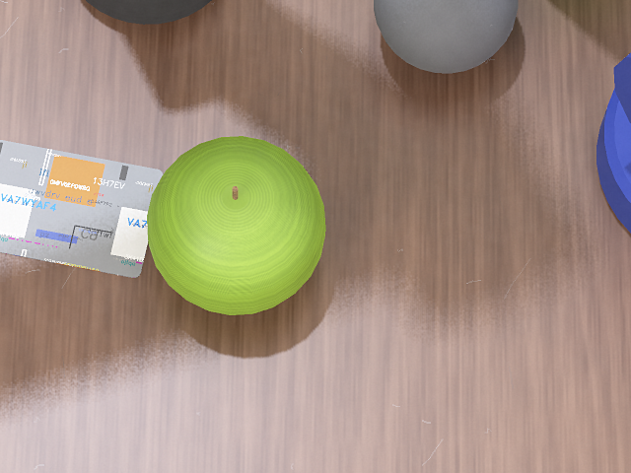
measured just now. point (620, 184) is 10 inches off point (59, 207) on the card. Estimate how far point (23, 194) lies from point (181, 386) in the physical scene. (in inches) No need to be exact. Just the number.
5
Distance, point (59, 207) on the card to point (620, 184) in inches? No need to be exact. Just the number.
10
